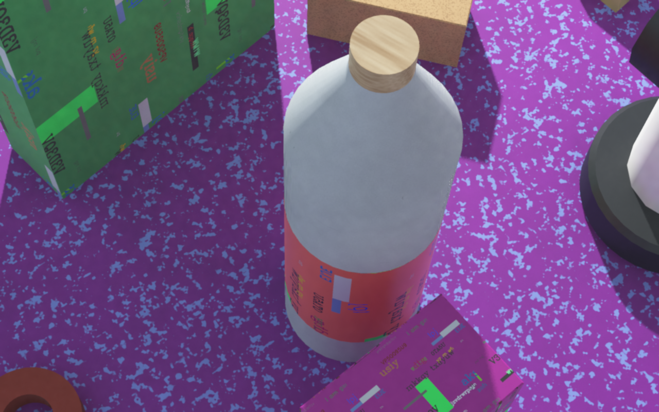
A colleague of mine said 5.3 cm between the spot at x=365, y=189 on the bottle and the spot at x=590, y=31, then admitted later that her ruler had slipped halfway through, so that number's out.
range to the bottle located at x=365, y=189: 57.5 cm
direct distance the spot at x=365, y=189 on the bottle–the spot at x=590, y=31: 39.3 cm
